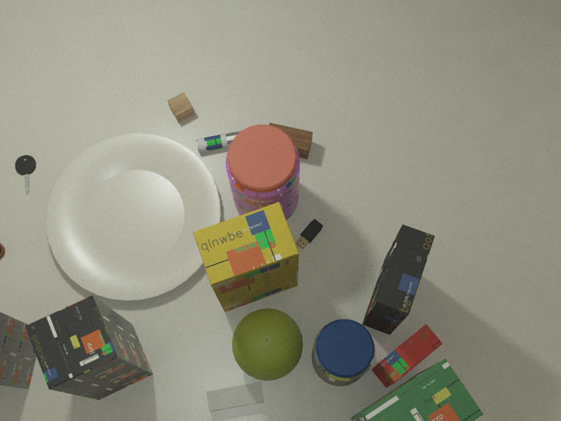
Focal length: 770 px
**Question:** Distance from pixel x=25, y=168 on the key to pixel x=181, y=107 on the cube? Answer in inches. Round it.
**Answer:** 9 inches

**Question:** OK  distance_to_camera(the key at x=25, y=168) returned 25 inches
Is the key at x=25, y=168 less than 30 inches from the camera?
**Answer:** yes

